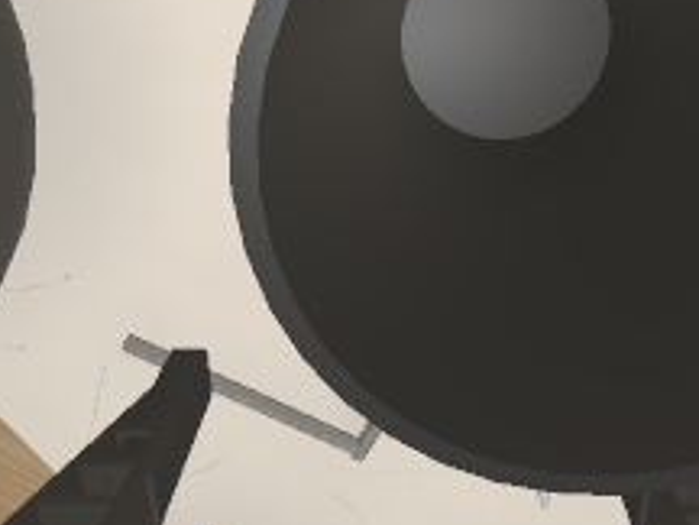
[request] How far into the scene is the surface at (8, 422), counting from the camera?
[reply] 23 cm
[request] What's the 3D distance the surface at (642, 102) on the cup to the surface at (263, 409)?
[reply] 14 cm
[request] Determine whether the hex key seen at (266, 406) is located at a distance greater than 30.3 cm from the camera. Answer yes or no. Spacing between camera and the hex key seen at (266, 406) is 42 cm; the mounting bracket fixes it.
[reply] yes
